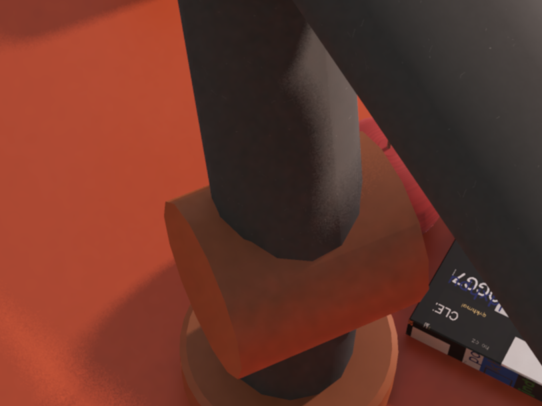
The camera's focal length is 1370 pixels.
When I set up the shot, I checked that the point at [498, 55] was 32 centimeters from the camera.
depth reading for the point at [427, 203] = 61.3 centimeters.
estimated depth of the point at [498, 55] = 32 centimeters.
